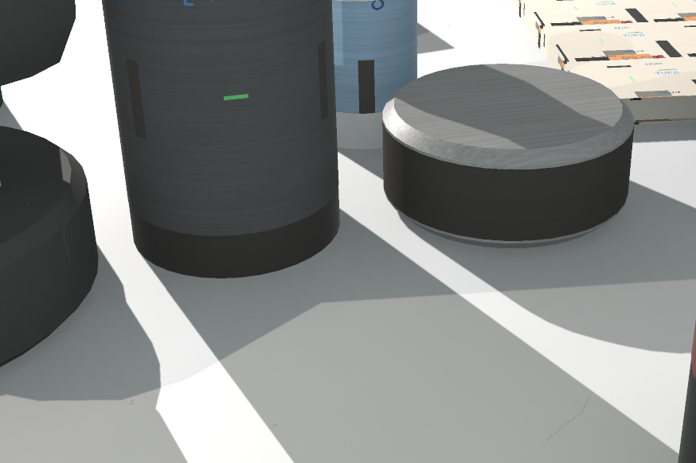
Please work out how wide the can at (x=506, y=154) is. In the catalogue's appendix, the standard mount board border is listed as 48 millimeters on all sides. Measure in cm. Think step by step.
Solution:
Distance from the camera: about 35.1 cm
Endpoints: (383, 155), (631, 155)
Size in pixels = 631 - 383 = 248 px
Focal length: about 1060 px
True size = distance from the camera * size in pixels / focal length = 35.1 * 248 / 1060 = 8.2 cm
